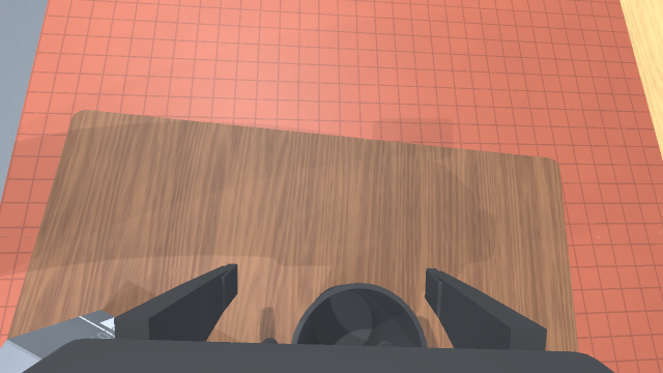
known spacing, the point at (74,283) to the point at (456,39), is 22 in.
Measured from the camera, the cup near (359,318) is 11.9 in away.
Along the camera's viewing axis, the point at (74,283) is 11.5 in out.
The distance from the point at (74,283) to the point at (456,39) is 22 in.
